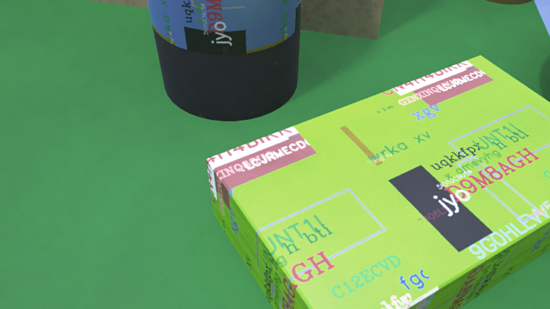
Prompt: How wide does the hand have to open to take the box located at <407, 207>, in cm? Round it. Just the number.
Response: 9

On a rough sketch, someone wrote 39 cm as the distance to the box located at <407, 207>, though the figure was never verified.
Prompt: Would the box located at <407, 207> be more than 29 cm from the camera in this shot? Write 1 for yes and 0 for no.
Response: 0

